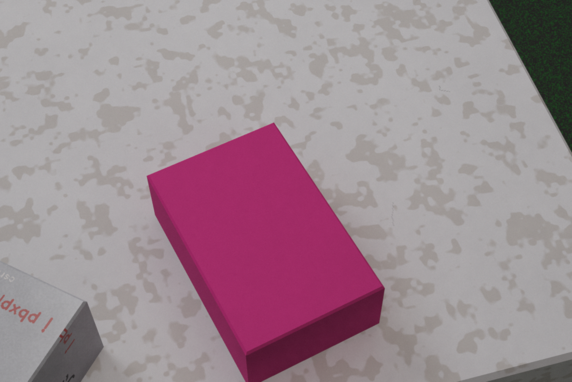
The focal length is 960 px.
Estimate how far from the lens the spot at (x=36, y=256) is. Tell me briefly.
0.369 m.

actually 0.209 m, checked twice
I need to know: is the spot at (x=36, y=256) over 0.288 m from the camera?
No

